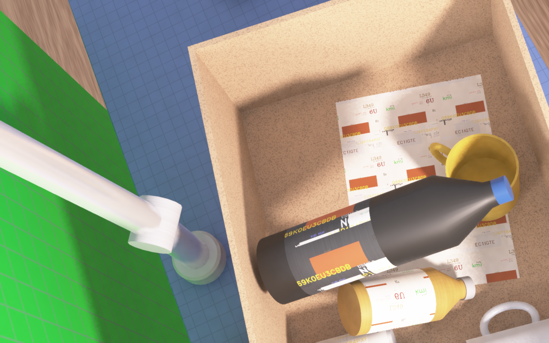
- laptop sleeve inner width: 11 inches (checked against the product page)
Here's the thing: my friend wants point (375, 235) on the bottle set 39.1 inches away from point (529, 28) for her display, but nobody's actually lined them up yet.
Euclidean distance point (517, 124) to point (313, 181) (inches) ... 11.5
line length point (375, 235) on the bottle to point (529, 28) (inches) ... 42.6
